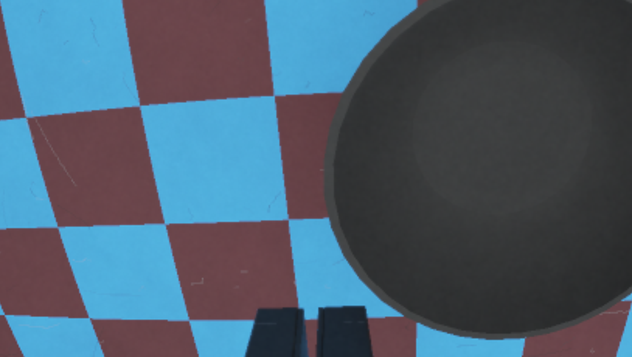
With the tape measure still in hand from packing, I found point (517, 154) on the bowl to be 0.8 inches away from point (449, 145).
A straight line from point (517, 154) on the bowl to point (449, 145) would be 0.8 inches long.
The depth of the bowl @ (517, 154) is 6.3 inches.
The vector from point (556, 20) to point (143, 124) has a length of 4.6 inches.
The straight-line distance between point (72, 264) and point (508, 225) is 5.7 inches.
